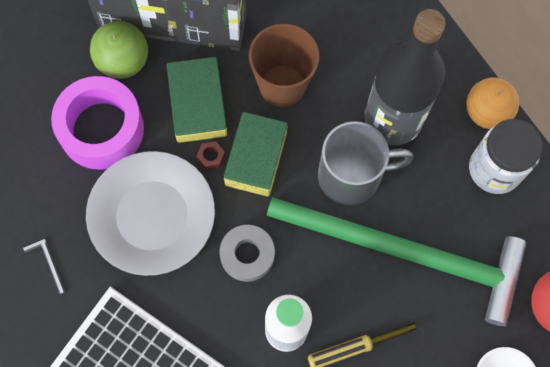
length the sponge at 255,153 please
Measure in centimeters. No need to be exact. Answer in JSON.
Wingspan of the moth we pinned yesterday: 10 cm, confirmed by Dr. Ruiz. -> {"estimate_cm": 10}
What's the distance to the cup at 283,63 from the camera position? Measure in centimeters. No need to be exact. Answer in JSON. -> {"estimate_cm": 119}
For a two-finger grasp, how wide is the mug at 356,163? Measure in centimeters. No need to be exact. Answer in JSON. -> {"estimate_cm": 11}
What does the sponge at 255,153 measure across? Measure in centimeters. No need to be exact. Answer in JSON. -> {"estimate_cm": 6}
